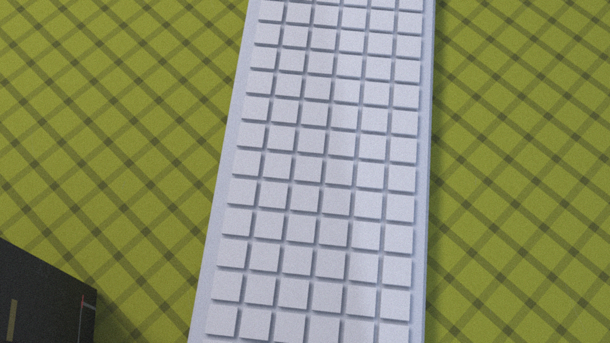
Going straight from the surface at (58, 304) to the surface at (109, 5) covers 232 mm.
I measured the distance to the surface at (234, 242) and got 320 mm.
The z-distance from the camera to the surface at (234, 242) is 320 mm.
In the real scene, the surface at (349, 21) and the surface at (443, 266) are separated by 165 mm, point to point.
